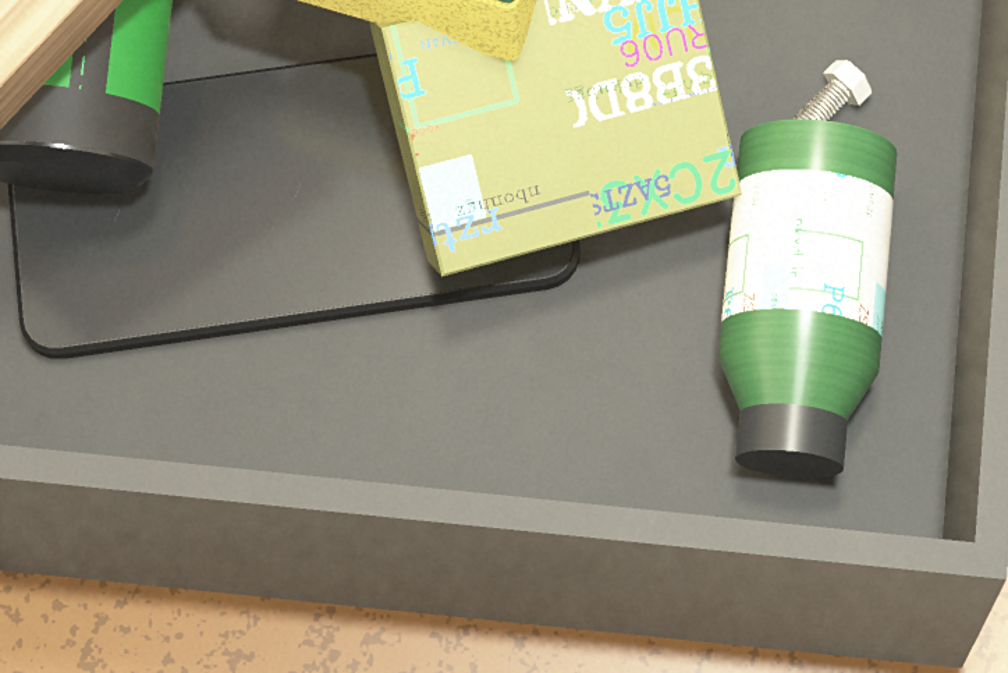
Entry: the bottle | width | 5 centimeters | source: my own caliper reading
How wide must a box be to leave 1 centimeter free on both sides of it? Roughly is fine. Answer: Going by the figure you gave, it's 7 centimeters.
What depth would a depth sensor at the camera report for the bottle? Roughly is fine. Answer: It's 94 centimeters away.
